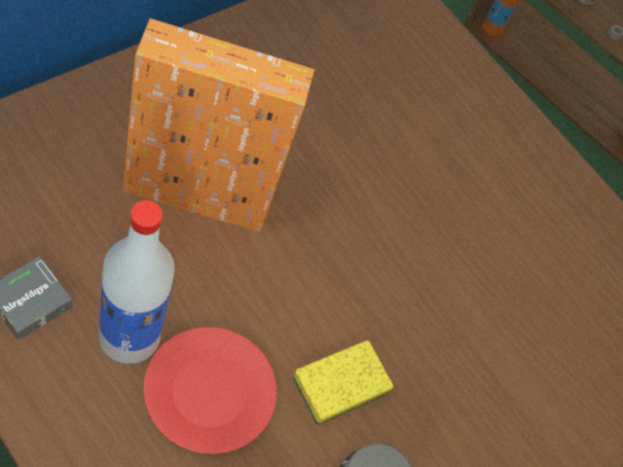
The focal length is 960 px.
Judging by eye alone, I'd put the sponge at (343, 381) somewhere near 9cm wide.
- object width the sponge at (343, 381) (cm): 7
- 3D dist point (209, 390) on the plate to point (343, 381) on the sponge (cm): 17
